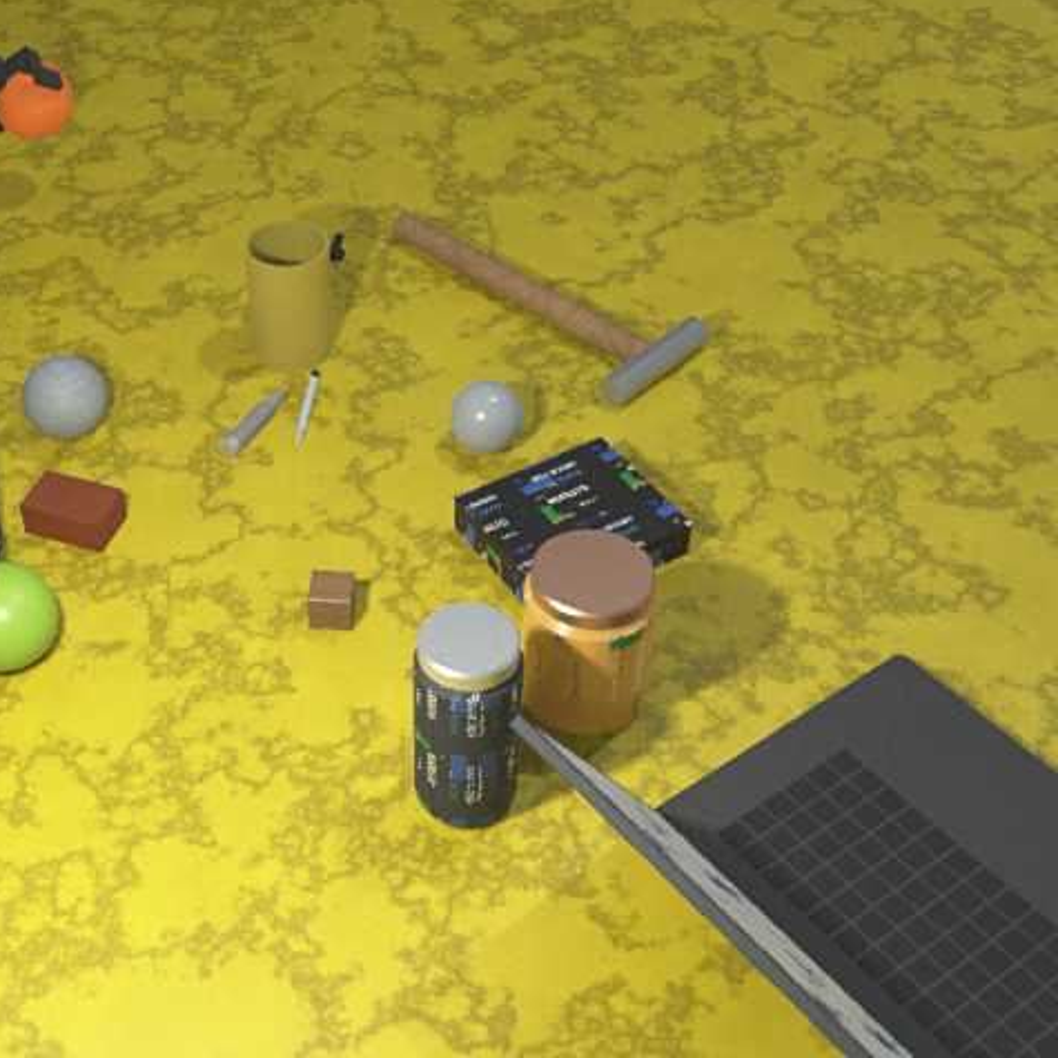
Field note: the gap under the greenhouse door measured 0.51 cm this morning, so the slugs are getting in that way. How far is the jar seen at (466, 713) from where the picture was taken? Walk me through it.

True size ≈ 6.2 cm
Edges: (415, 713), (520, 713)
Apparent size = 520 - 415 = 105 px
Focal length ≈ 1760 px
Depth = focal length × true size / apparent size = 1760 × 6.2 / 105 = 103.9 cm
